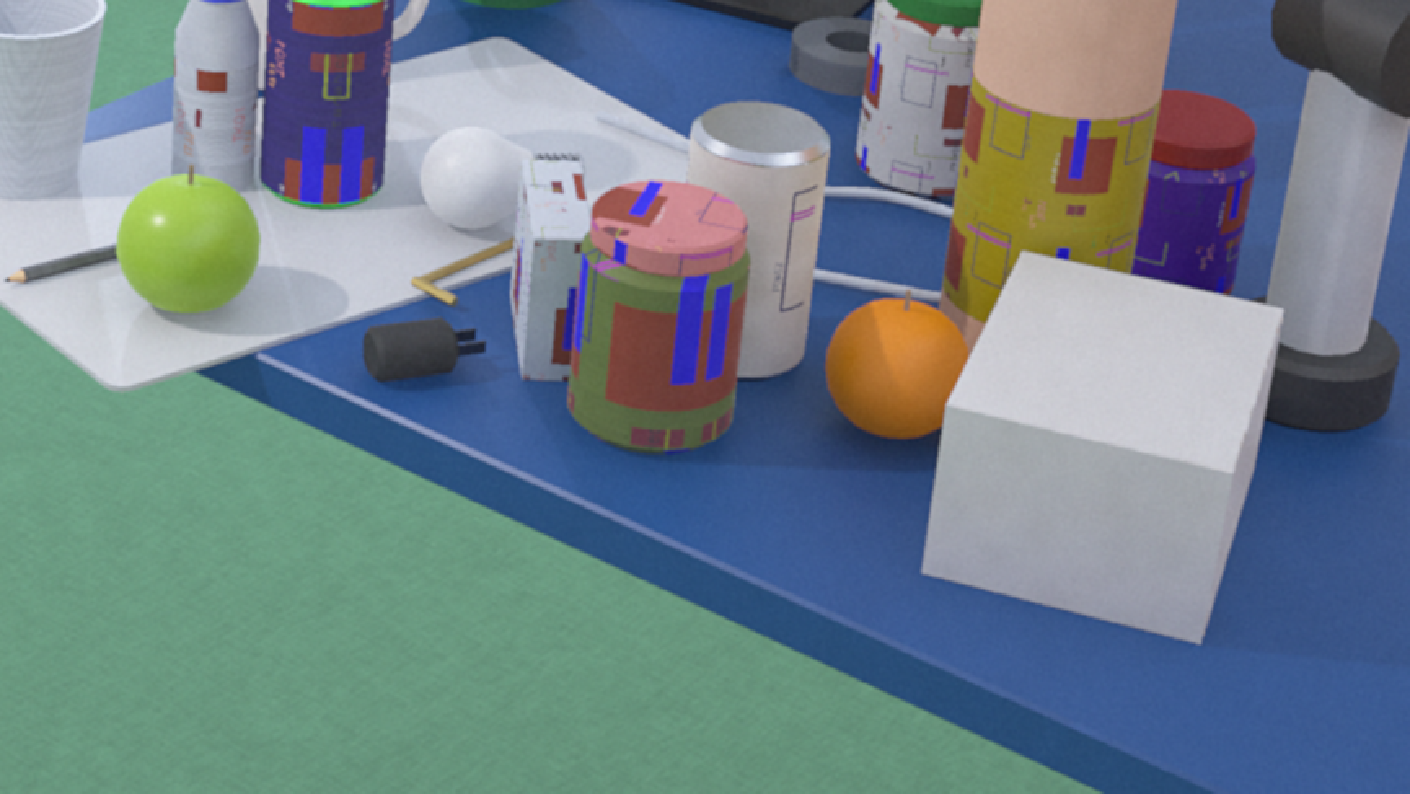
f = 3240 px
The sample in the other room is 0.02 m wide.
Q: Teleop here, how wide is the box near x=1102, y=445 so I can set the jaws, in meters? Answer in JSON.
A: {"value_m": 0.13}
